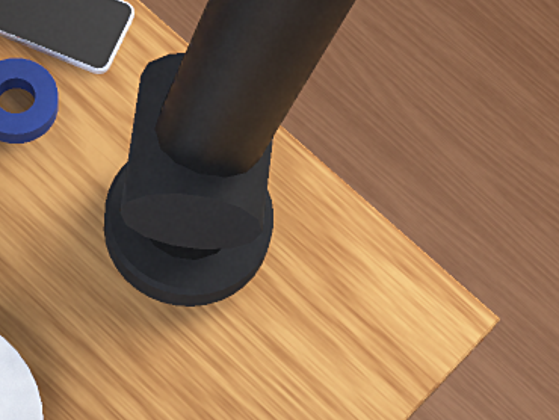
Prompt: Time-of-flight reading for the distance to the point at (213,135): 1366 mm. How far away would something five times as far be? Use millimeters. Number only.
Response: 6830

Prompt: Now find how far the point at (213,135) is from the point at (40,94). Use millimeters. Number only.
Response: 365

